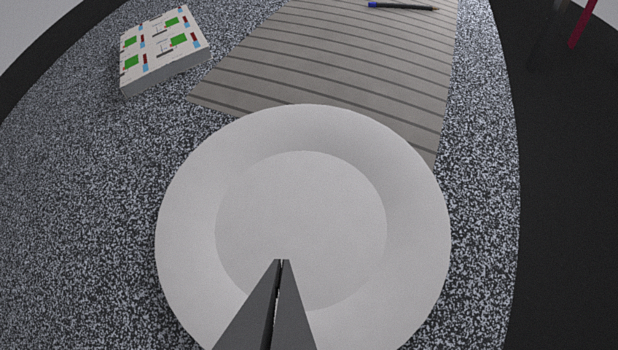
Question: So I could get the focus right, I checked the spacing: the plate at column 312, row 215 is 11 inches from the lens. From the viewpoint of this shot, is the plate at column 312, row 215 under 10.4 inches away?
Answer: no

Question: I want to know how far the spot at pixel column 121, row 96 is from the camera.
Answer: 16 inches

